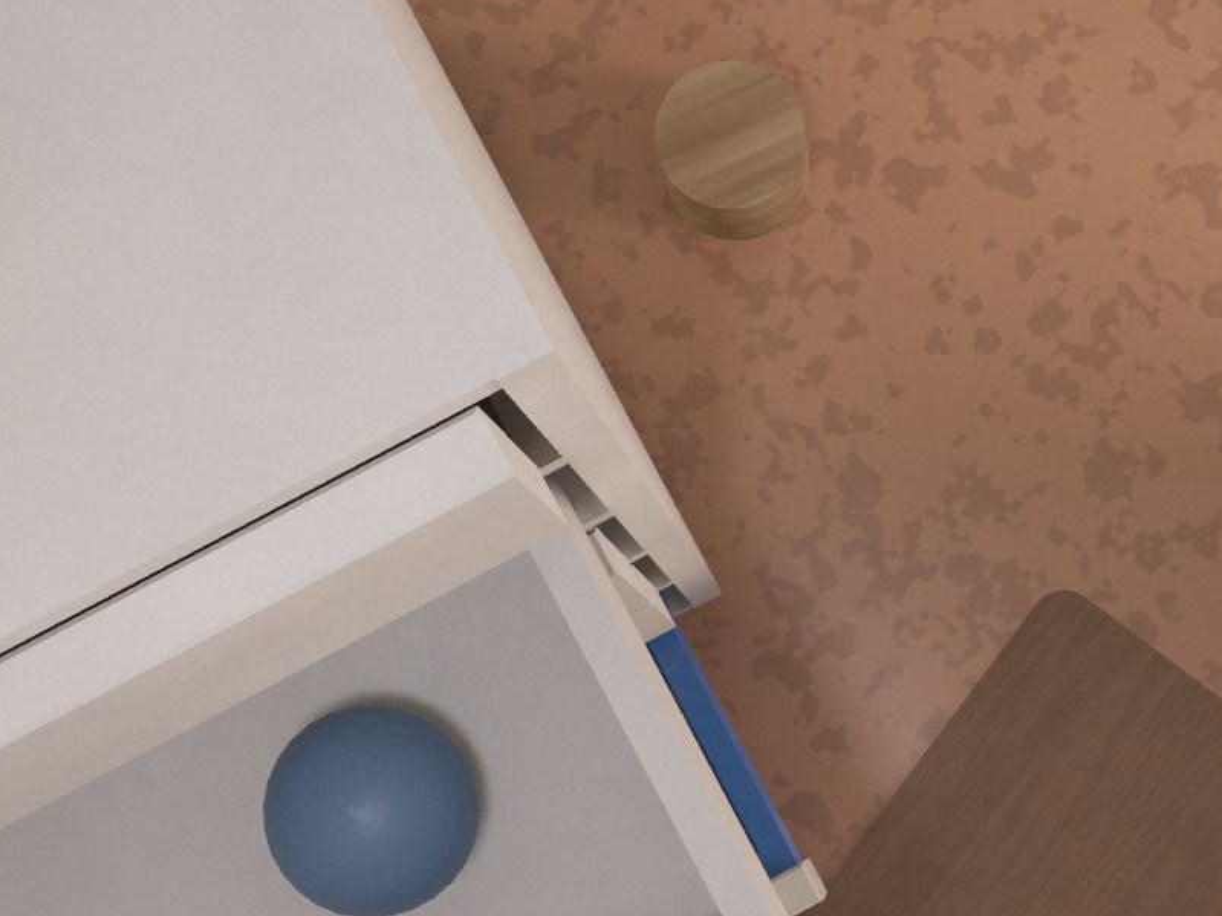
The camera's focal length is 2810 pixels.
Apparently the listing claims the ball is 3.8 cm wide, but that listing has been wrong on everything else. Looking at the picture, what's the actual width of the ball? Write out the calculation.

Distance ≈ 55.3 cm
Edge pixels: (294, 888), (447, 735)
Apparent size = √((447 - 294)² + (888 - 735)²) = 216 px
Real size = distance · apparent size / focal length = 55.3 · 216 / 2810 = 4.3 cm
